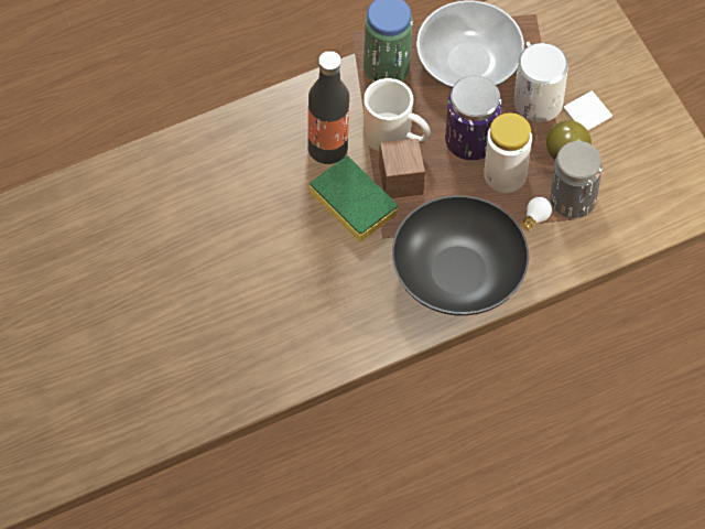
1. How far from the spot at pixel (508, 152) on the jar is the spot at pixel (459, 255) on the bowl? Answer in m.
0.17
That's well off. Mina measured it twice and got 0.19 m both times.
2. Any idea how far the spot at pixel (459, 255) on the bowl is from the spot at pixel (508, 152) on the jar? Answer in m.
0.19
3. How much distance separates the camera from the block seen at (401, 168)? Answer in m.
5.49
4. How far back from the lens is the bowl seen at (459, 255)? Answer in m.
5.48
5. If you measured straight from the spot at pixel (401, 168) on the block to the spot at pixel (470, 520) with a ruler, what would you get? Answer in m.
1.14
